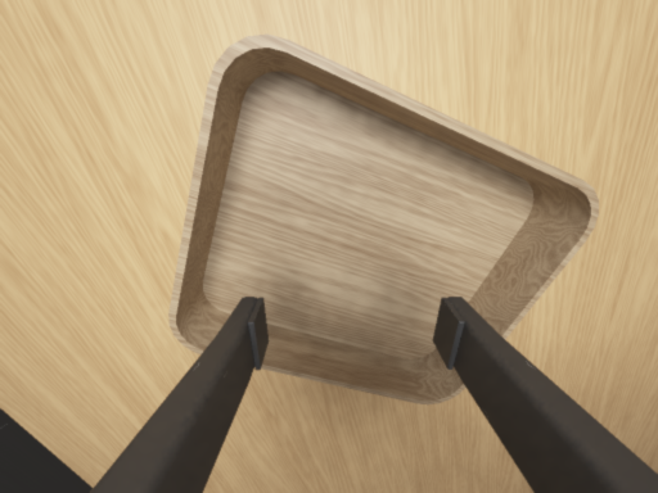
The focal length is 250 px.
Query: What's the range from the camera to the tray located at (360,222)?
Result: Roughly 161 millimeters
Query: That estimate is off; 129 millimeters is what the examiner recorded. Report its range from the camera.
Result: 129 millimeters
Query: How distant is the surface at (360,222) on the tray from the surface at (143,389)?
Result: Roughly 184 millimeters
